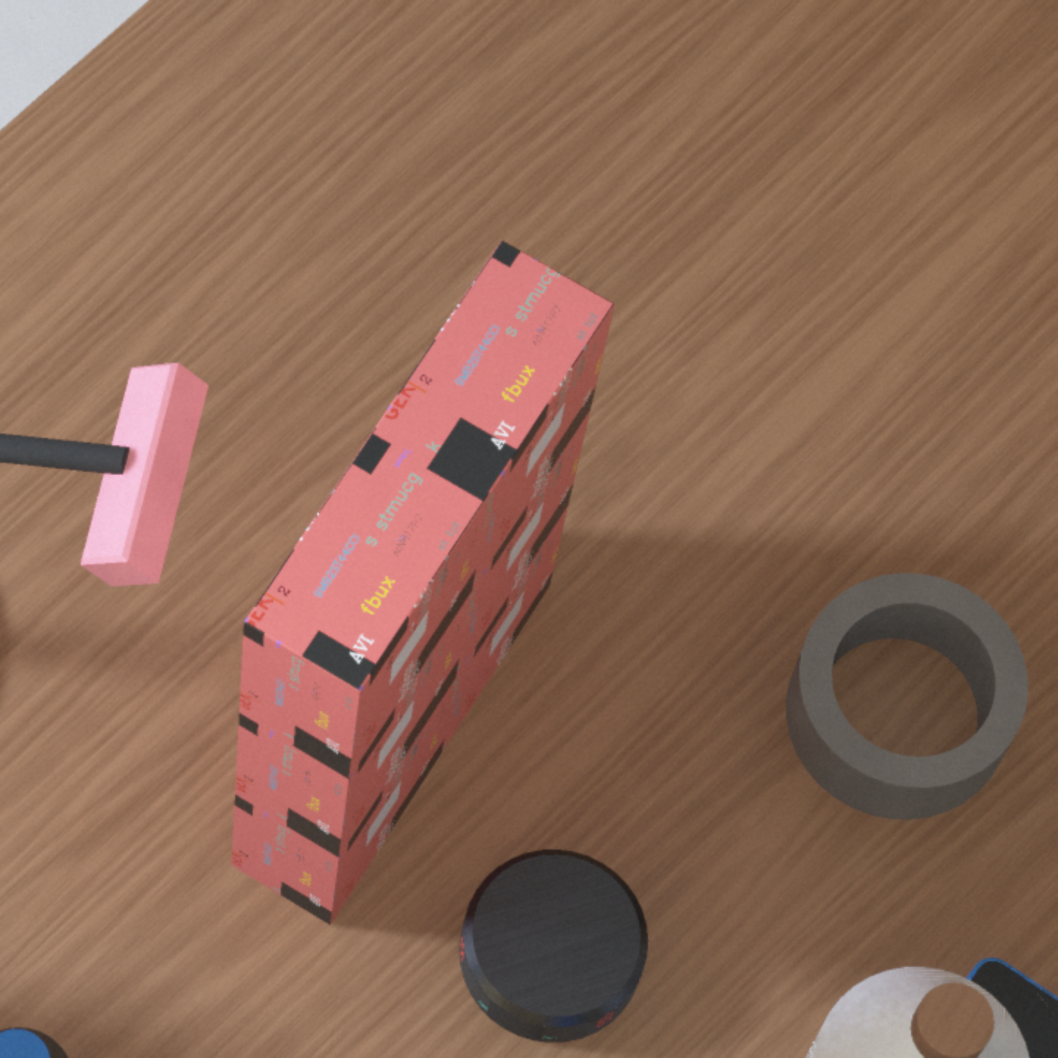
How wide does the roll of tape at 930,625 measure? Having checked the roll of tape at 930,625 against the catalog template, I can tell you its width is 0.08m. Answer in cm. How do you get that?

Physical size = 8.0 cm (given)
No estimate is needed, so the answer is 8.0 cm.
